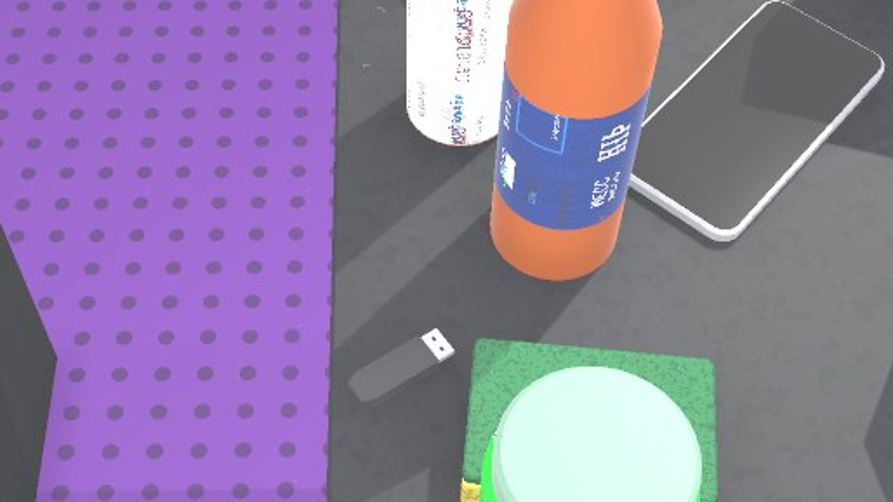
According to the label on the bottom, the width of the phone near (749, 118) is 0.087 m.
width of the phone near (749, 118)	0.087 m
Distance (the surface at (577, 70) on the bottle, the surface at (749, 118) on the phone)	0.228 m
